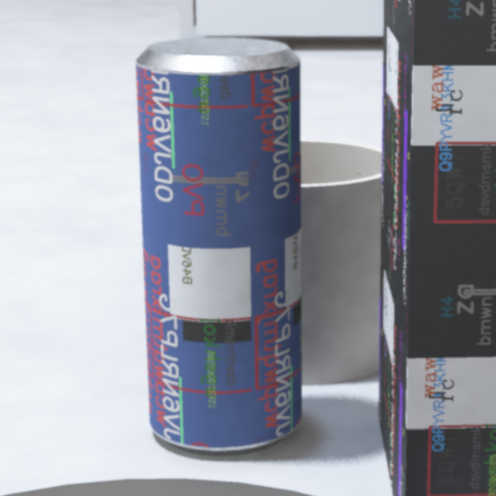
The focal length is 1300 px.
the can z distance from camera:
41 cm.
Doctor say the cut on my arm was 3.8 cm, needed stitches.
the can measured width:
5.1 cm.
